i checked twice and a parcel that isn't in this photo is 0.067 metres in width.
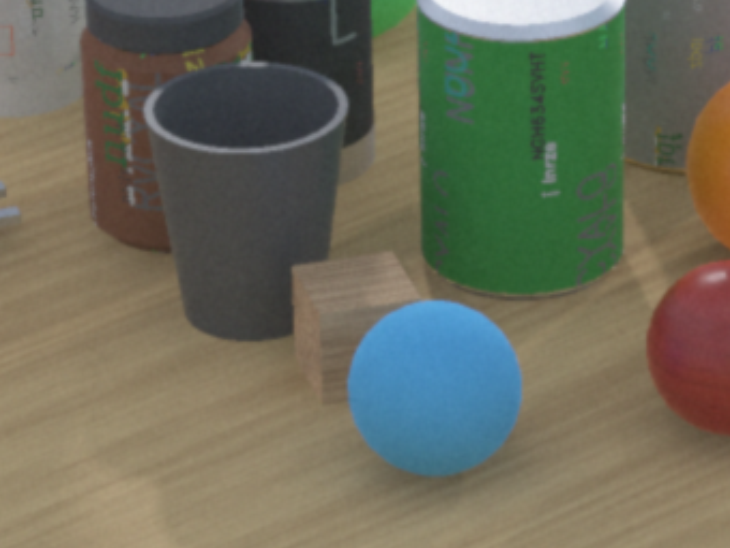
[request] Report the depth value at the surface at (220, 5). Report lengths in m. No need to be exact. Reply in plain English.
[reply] In camera coordinates, the surface at (220, 5) has a depth of 1.6 metres.
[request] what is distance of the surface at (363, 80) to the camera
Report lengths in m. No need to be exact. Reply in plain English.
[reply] The range from the camera to the surface at (363, 80) is 1.6 metres.
